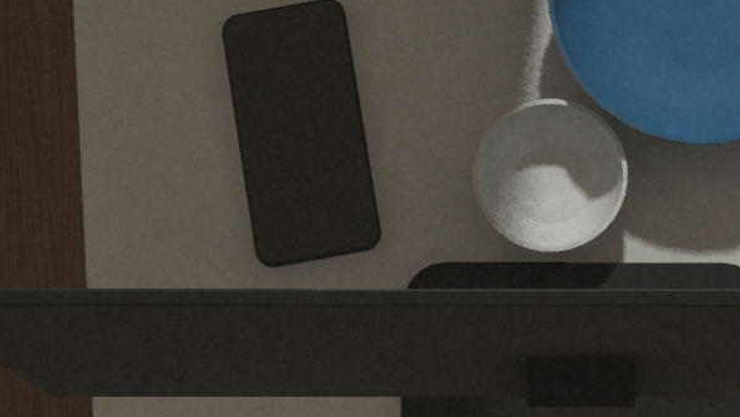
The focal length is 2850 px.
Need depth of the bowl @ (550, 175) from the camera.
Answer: 1.76 m
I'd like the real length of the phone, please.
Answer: 0.16 m
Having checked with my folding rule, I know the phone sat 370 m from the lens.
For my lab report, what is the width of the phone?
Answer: 0.08 m
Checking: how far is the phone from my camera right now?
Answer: Roughly 1.76 m. The 370 m figure must have the wrong number or unit.
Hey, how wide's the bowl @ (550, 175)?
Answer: 0.09 m
